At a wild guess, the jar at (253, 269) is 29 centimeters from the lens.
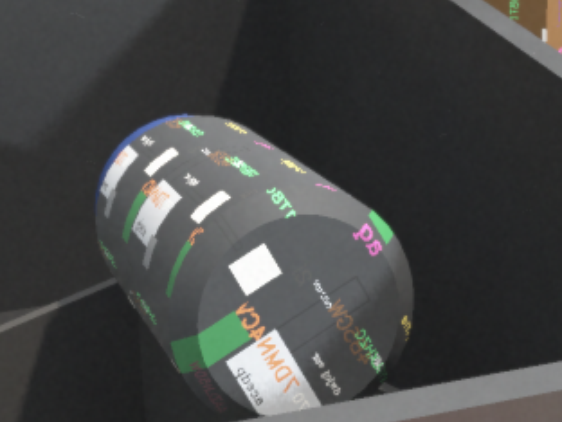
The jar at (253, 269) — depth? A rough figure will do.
approx. 40 centimeters
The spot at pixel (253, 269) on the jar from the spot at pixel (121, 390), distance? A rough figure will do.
approx. 18 centimeters
